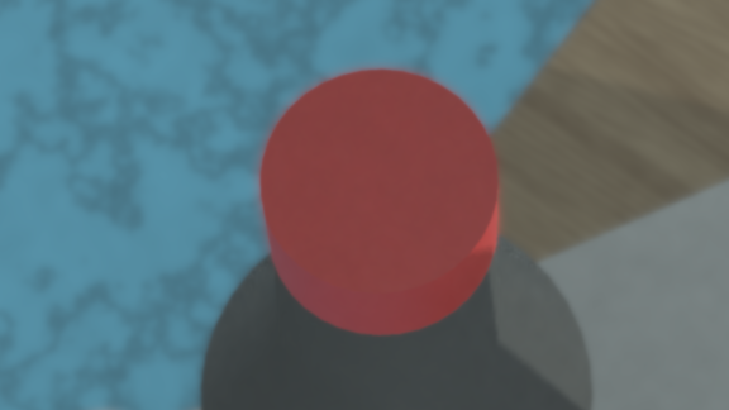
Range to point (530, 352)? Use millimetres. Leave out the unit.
452

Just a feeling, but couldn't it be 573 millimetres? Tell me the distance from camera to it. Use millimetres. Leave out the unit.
452

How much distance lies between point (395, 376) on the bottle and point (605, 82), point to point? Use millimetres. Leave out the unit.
898

